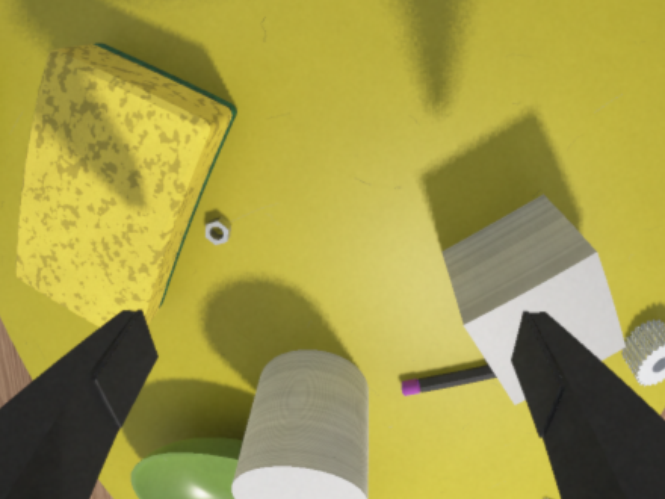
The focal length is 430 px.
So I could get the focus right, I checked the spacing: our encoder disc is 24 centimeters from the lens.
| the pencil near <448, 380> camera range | 20 centimeters |
